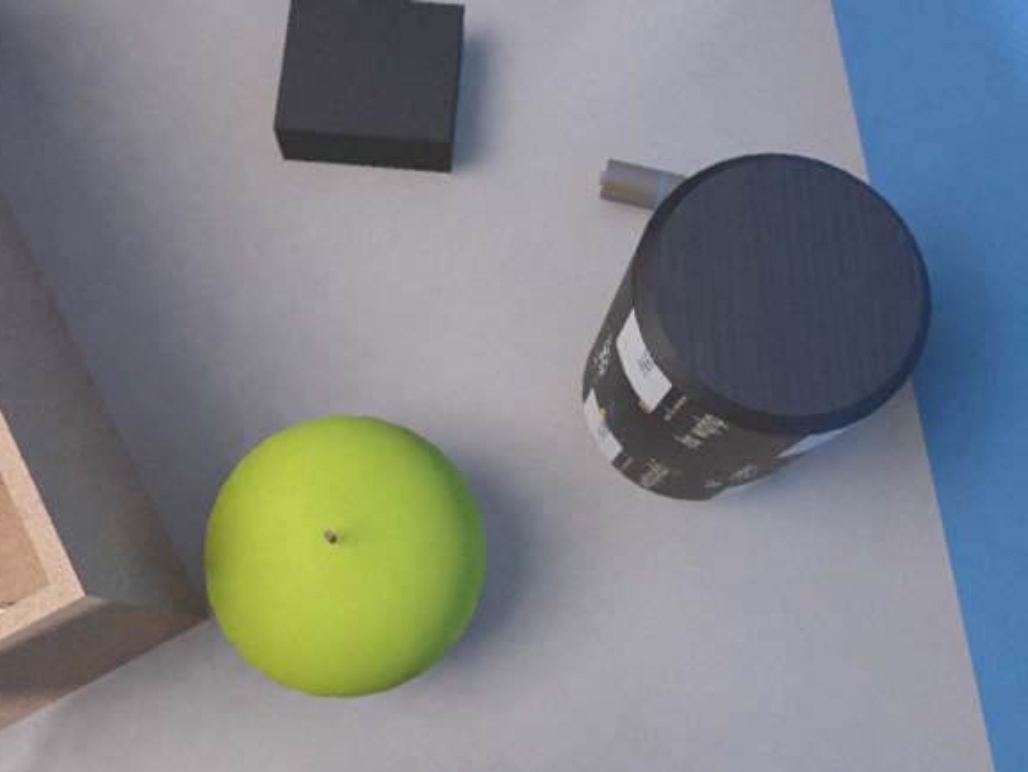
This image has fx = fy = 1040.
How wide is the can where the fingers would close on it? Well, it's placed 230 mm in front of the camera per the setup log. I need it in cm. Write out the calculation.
Distance = 23.0 cm (as stated)
Endpoints: (668, 195), (817, 444)
Size in the image = √((817 − 668)² + (444 − 195)²) = 290 px
Real size = distance × size in the image ÷ focal length = 23.0 × 290 ÷ 1040 = 6.4 cm
